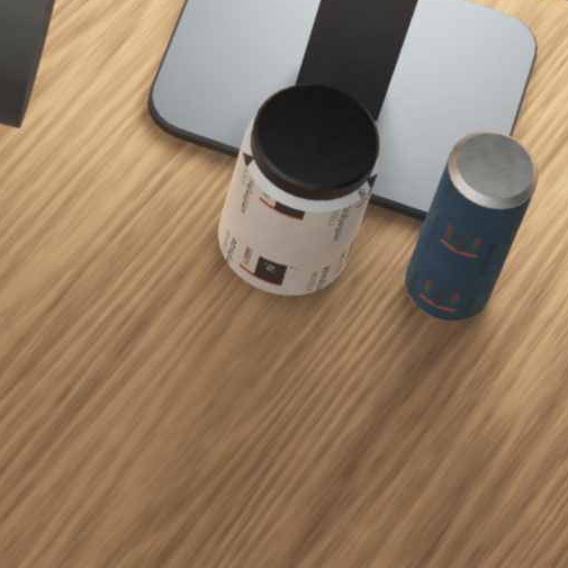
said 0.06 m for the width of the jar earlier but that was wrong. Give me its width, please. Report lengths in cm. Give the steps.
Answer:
Depth ≈ 196.5 cm
Endpoints: (235, 168), (364, 211)
Apparent size = √((364 − 235)² + (211 − 168)²) = 136 px
Focal length ≈ 3410 px
Actual size = depth × apparent size ÷ focal length = 196.5 × 136 ÷ 3410 = 7.8 cm
